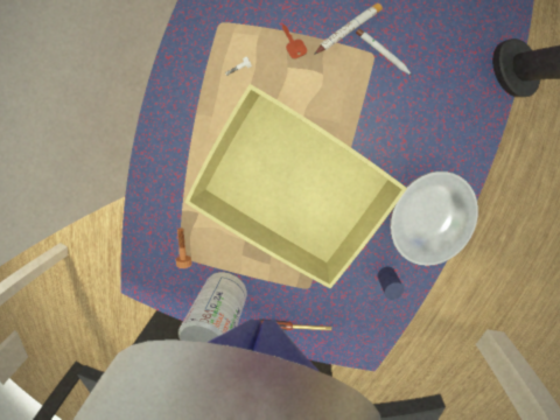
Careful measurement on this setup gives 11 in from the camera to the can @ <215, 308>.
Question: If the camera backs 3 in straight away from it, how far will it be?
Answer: 14 in

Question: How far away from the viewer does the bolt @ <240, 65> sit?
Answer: 10.5 in

